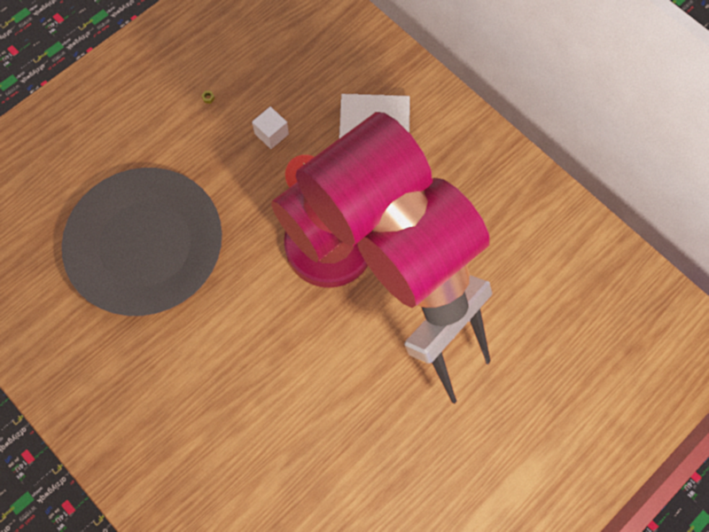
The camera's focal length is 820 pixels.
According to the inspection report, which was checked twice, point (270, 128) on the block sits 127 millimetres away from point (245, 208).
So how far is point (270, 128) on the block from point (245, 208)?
127 millimetres
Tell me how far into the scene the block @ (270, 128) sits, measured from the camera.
around 1232 millimetres
